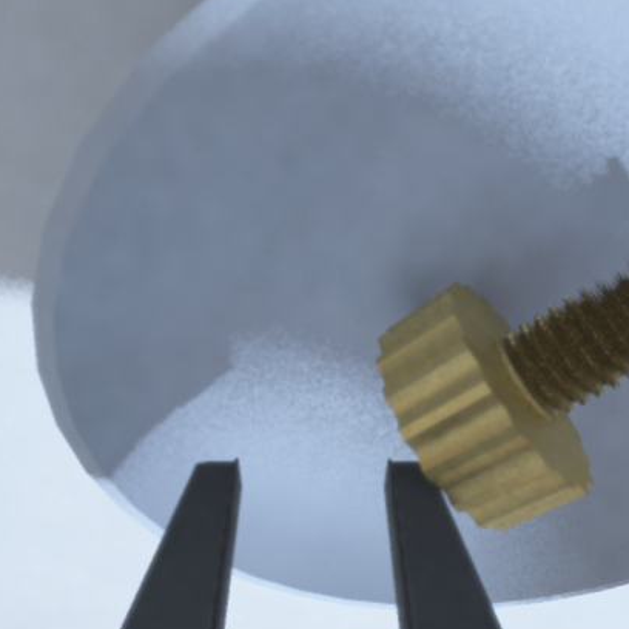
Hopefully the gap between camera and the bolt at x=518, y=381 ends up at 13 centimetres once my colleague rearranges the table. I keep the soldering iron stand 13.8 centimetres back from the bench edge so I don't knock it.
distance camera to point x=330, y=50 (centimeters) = 7.8
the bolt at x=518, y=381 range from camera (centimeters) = 10.2
